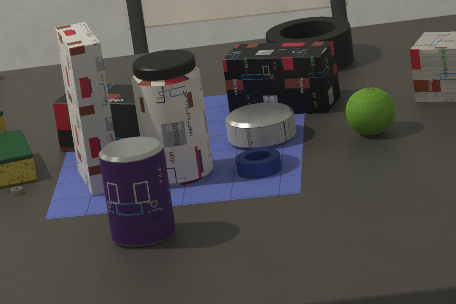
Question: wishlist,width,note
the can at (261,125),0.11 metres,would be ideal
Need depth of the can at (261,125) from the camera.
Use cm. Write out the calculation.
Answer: Real span ≈ 8.4 cm
Edges: (227, 129), (294, 122)
Span in the image = √((294 - 227)² + (129 - 122)²) = 67 px
Focal length ≈ 2460 px
Depth = focal length × real span / span in the image = 2460 × 8.4 / 67 = 308.4 cm
